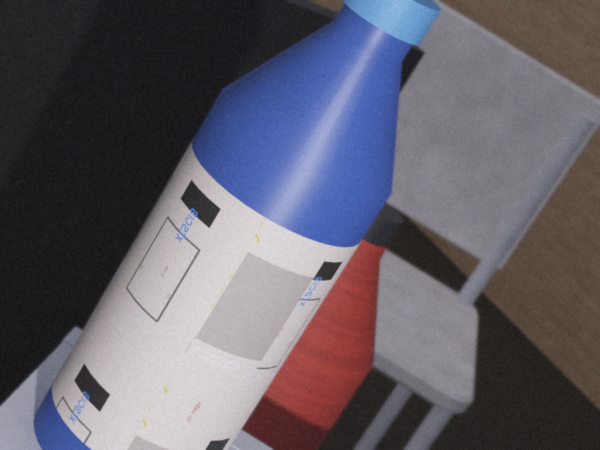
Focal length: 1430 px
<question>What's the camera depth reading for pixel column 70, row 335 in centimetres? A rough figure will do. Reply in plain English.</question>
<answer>I'd estimate 58 cm.</answer>
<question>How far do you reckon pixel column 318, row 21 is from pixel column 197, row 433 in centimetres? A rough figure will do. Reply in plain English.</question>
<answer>Around 50 cm.</answer>
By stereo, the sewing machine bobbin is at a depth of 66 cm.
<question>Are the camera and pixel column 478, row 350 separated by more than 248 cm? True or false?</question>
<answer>true</answer>
